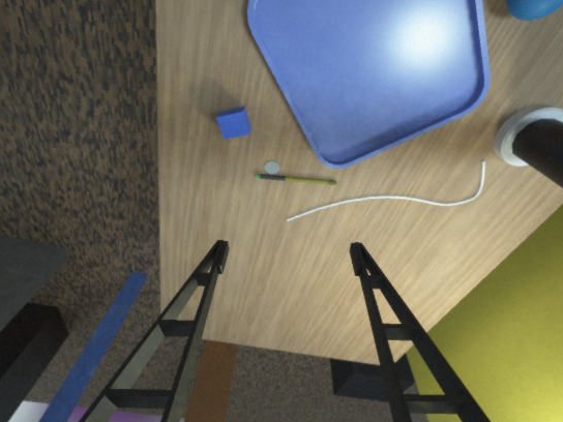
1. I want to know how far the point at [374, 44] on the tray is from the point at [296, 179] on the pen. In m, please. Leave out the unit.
0.218
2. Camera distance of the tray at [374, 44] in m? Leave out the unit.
0.323
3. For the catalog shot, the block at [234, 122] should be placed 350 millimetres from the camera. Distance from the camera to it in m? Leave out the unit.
0.369
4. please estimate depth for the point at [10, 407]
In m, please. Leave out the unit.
1.929
